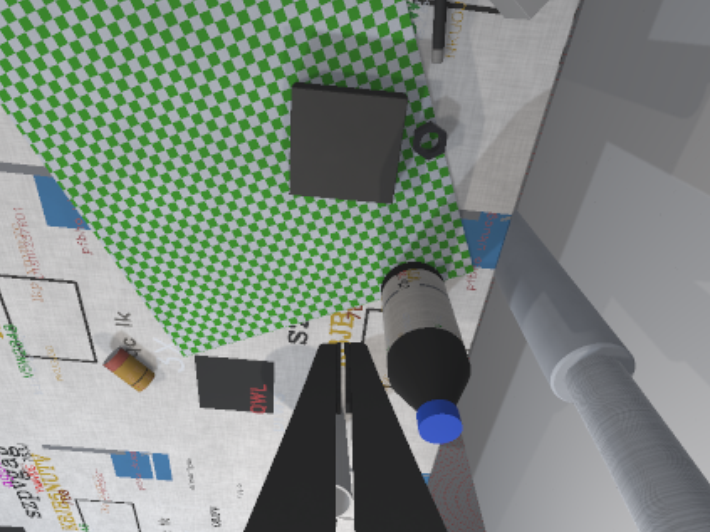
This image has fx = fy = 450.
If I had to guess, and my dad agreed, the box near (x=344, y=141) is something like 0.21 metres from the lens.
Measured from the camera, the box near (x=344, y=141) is 0.359 metres away.
